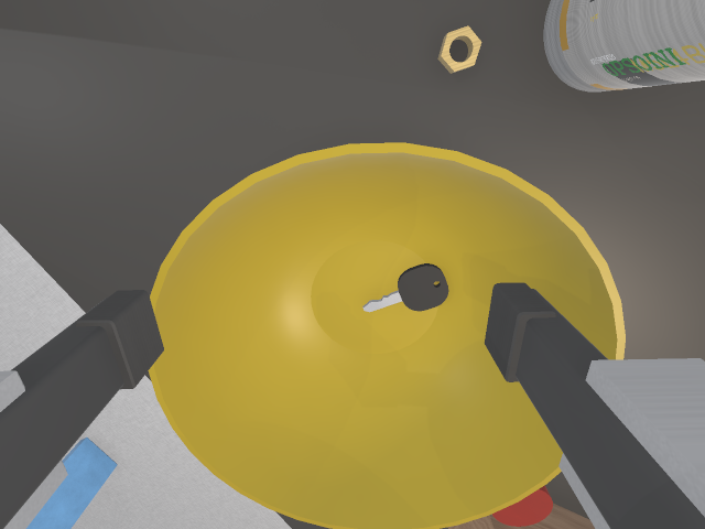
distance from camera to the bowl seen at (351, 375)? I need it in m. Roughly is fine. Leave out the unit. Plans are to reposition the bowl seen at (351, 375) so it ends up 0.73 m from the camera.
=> 0.23
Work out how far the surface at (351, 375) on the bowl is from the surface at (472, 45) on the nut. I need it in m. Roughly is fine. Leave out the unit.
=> 0.2
